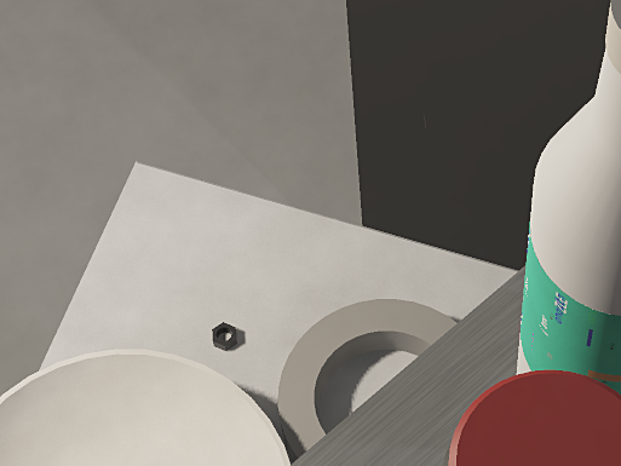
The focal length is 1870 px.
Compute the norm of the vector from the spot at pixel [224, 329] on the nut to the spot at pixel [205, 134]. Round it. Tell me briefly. It's about 105cm.
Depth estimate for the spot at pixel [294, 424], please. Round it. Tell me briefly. The depth is 98cm.
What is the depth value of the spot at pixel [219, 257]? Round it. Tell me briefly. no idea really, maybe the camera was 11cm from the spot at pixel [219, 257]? Close to 106cm.
